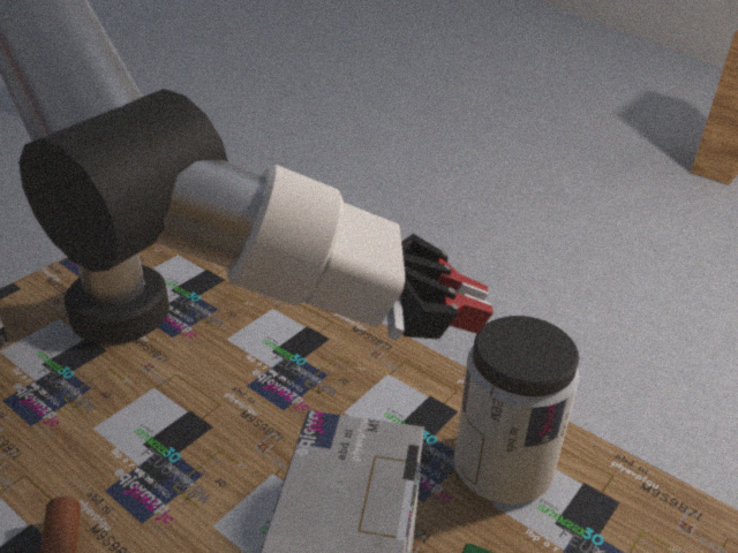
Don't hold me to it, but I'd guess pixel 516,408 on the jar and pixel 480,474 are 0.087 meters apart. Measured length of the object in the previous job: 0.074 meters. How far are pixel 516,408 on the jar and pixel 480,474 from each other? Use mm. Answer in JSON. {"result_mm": 84}
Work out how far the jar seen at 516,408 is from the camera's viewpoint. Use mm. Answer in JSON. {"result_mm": 523}
